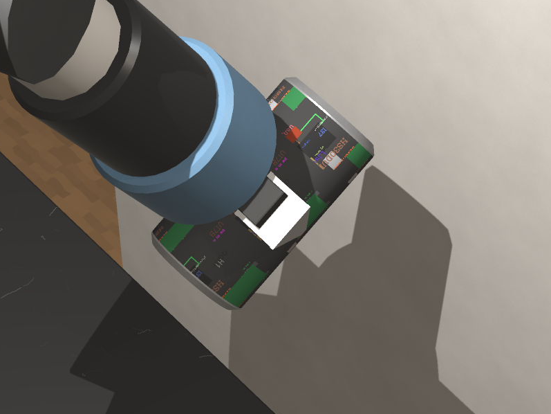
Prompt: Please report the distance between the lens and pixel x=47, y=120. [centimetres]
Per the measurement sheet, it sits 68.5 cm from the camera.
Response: 68.5 cm

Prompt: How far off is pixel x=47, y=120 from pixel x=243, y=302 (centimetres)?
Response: 21.1 cm

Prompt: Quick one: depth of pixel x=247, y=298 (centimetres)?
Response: 85.6 cm

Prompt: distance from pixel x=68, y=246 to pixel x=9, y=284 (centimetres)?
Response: 5 cm

